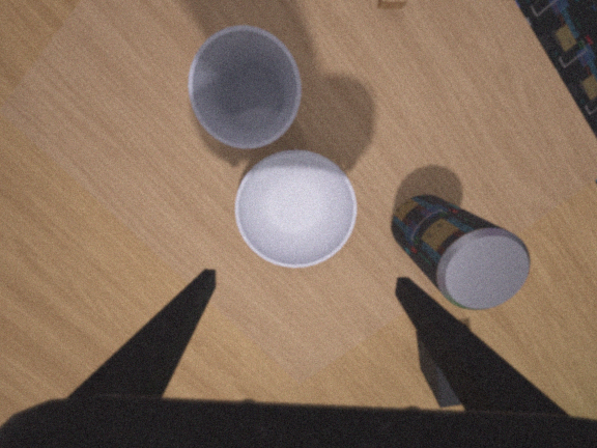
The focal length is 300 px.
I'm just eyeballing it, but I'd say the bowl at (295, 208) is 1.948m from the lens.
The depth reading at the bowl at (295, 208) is 0.33m.
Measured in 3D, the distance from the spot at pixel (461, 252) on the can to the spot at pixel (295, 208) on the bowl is 0.166m.
